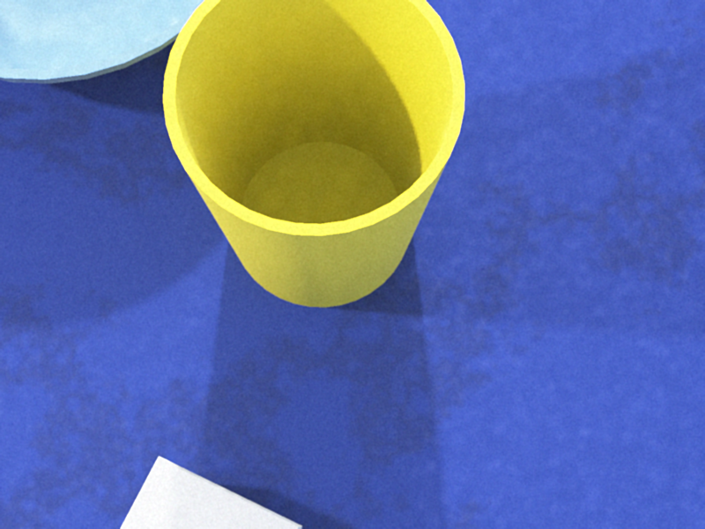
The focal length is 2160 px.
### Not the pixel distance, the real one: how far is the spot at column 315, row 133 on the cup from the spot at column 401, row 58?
68 mm

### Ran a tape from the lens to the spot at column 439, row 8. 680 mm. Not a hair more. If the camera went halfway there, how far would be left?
340 mm

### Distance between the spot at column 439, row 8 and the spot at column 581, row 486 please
158 mm

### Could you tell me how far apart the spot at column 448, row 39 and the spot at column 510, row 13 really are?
119 mm

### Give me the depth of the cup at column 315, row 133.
657 mm

